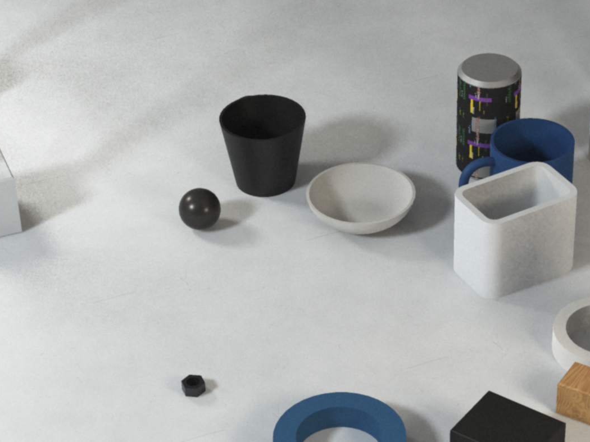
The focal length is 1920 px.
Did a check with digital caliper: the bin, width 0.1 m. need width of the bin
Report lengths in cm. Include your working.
Physical size = 10.0 cm, as given
No estimate is needed, so the answer is 10.0 cm.
